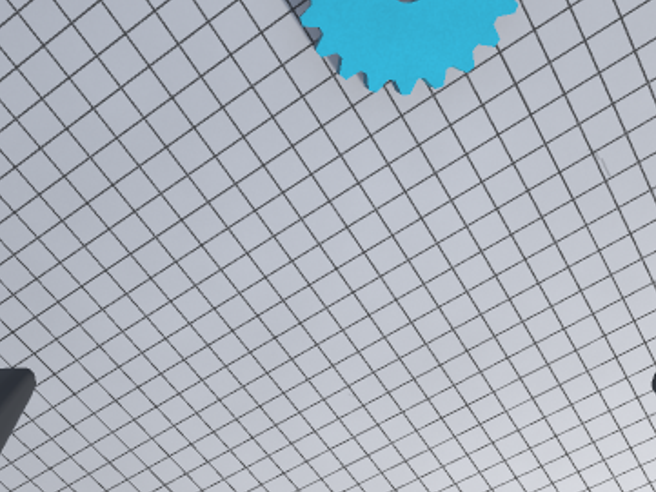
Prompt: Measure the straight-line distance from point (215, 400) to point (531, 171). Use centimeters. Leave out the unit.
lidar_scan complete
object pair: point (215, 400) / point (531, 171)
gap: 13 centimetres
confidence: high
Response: 13

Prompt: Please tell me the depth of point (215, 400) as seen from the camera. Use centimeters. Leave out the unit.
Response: 19.7

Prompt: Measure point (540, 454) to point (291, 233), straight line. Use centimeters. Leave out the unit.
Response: 13

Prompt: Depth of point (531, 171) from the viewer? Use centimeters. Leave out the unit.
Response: 17.3

